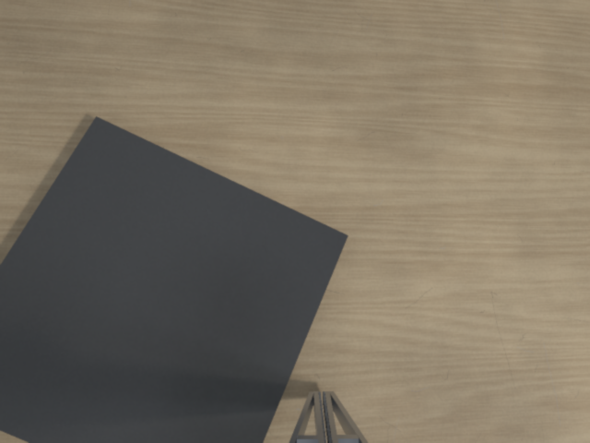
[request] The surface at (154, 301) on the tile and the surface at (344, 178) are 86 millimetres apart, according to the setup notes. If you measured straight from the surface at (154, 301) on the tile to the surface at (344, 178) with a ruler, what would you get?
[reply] 86 millimetres.
